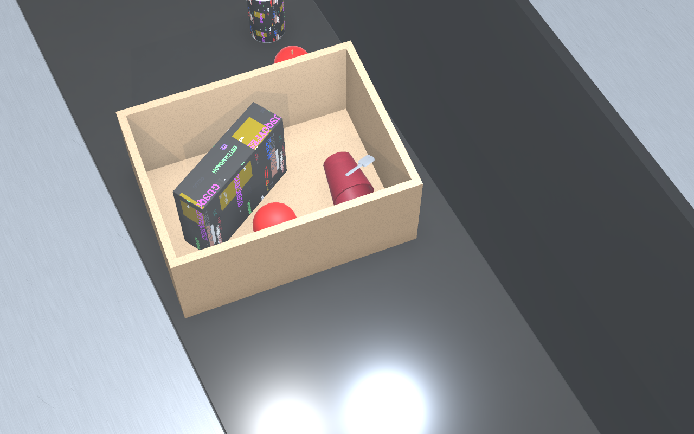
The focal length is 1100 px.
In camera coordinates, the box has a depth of 1.69 metres.
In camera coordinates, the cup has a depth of 1.79 metres.
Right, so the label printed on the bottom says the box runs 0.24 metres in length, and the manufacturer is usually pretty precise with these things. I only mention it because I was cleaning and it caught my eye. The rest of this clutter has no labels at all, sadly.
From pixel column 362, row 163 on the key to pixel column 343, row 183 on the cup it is 0.05 metres.
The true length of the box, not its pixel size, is 0.24 metres.
